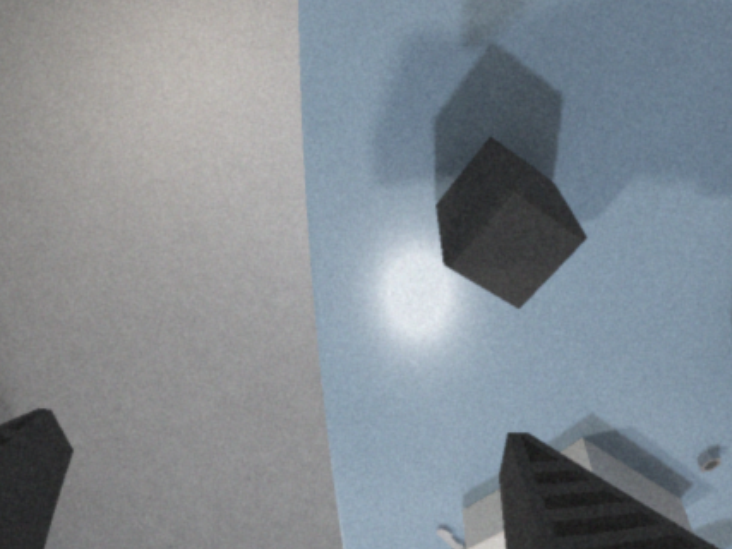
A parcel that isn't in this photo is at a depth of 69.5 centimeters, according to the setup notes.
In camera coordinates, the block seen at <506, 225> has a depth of 12.3 centimeters.
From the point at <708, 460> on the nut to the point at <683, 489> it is 4.1 centimeters.
